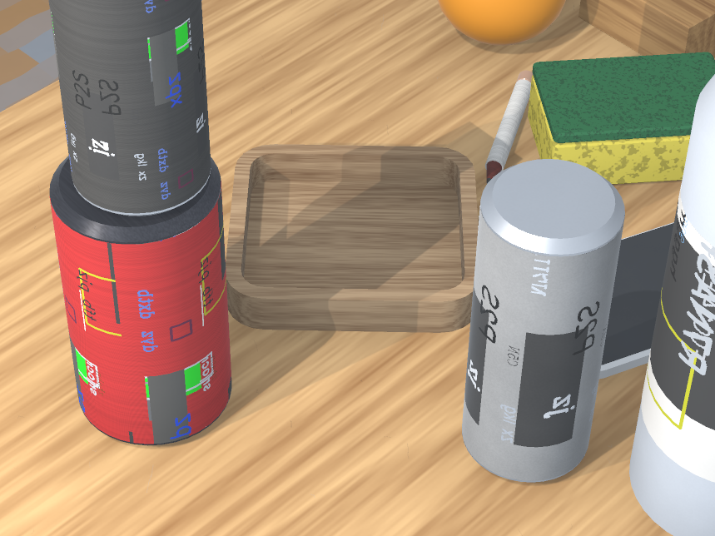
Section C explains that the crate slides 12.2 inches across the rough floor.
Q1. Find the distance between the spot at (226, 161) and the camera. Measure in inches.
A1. 33.7

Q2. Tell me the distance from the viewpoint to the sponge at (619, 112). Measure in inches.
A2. 32.8

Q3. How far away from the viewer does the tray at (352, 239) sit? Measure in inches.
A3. 32

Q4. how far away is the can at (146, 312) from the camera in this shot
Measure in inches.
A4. 26.1

